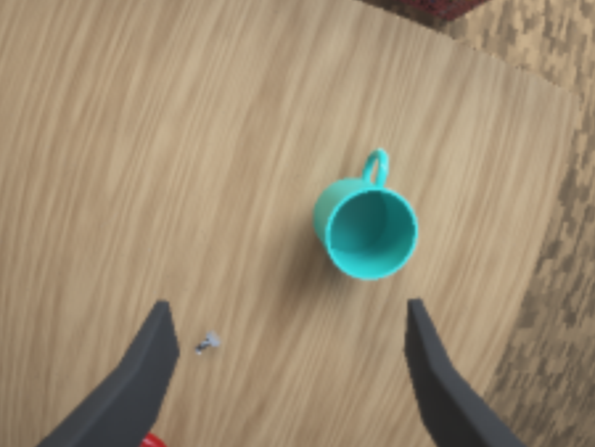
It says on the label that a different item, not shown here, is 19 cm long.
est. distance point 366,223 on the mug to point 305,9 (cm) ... 26
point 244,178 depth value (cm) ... 52
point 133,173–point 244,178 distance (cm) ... 13
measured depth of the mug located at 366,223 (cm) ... 54
